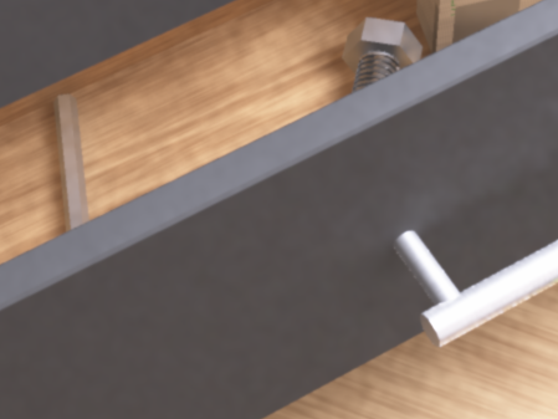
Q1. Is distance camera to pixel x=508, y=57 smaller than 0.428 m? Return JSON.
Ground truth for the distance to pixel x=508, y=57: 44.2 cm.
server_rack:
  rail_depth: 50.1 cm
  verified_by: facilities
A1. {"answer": false}

